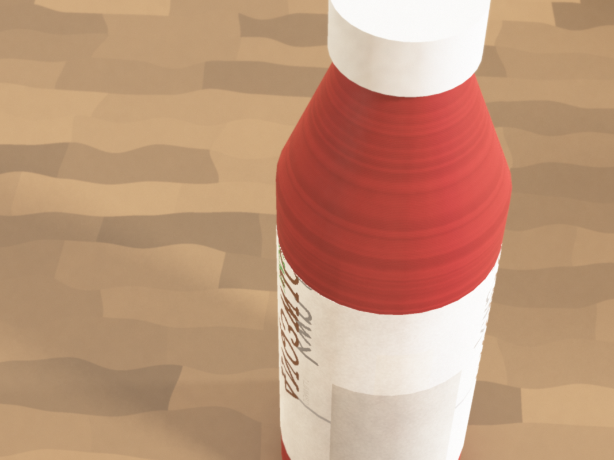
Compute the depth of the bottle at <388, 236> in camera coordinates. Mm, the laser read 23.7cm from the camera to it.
23.7cm
